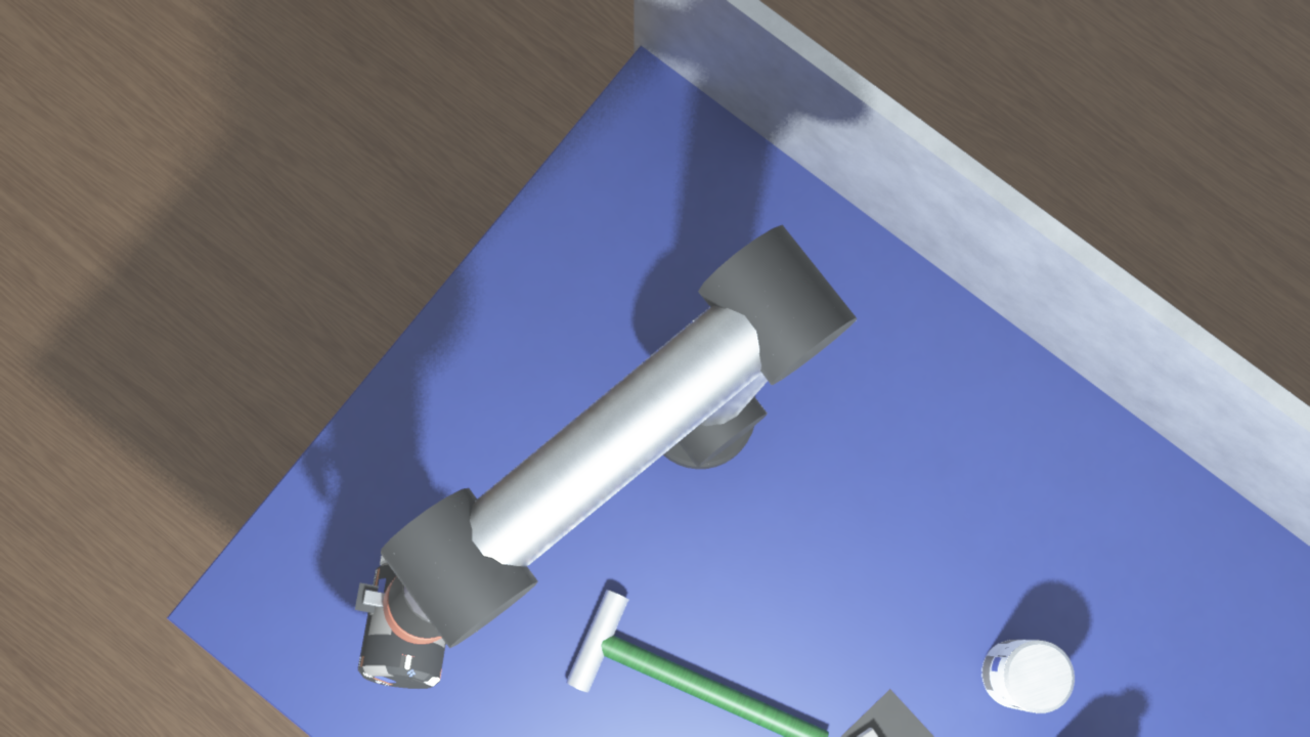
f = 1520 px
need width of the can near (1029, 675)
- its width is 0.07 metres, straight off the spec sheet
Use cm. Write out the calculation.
True size = 7.0 cm (as stated)
So the width is 7.0 cm.
